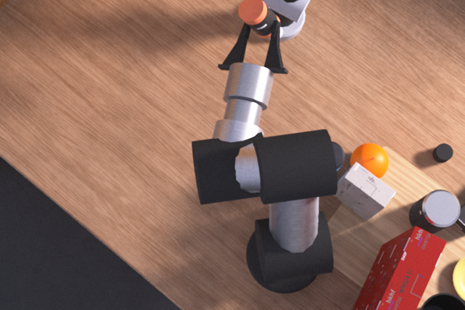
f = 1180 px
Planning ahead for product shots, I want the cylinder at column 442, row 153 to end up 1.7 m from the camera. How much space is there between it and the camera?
2.16 m.
